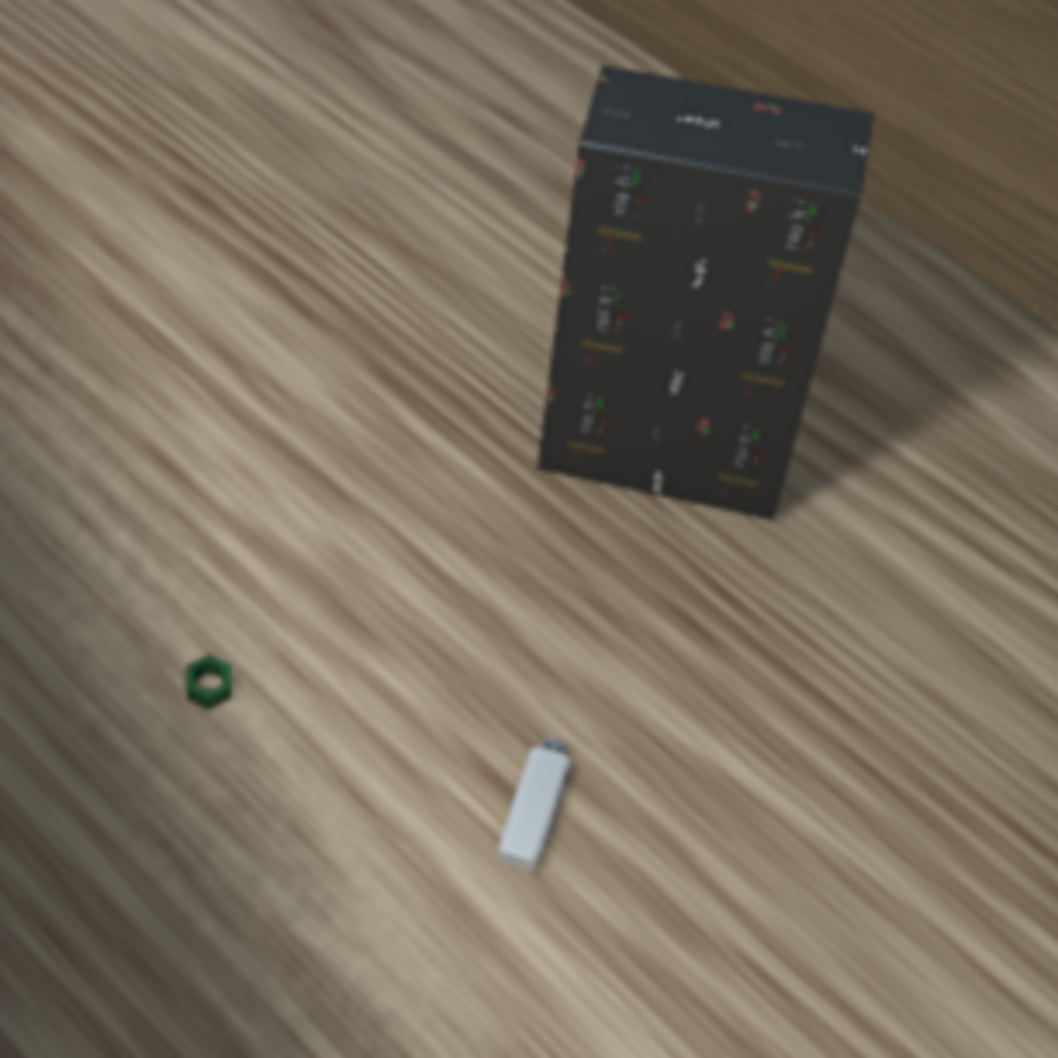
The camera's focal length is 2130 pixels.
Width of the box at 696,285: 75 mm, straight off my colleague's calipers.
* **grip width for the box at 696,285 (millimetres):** 75
